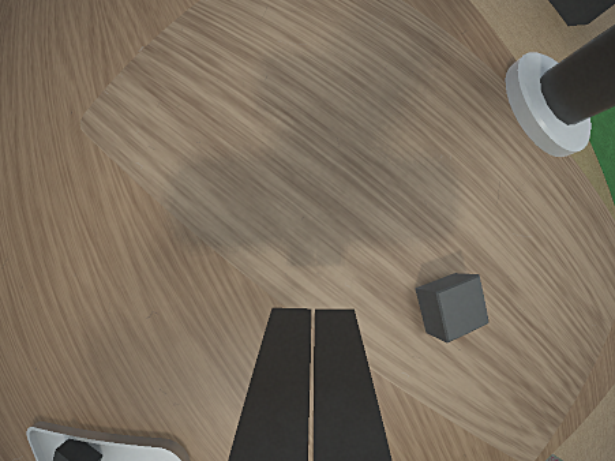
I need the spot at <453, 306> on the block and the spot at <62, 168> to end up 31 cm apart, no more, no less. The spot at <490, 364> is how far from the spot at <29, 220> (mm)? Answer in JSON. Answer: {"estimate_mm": 334}
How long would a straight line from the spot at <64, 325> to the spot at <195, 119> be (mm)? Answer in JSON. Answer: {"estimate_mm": 158}
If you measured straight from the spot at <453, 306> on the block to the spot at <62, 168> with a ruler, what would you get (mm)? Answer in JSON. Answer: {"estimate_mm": 255}
